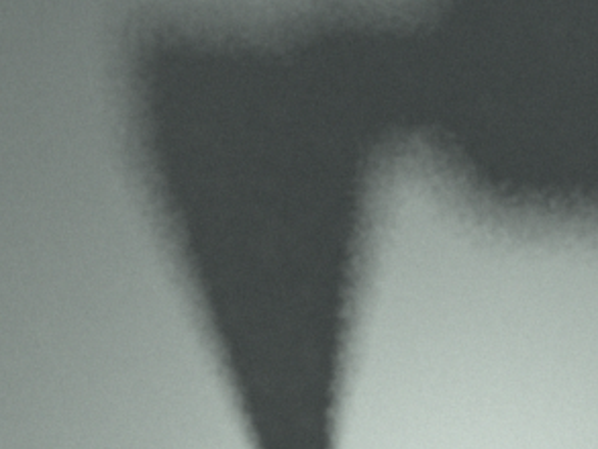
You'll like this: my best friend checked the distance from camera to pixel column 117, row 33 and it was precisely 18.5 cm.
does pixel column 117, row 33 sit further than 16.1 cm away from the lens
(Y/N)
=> Y
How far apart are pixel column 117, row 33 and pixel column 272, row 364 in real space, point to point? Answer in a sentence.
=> Measured point to point, pixel column 117, row 33 and pixel column 272, row 364 are 6.2 cm apart.
